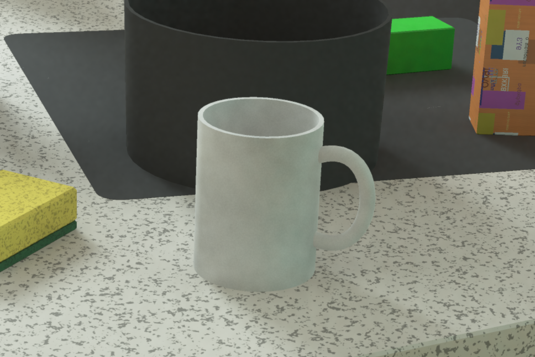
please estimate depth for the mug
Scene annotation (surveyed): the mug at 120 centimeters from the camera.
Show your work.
Distance = 120.0 cm (your figure)
Answer: 120.0 cm
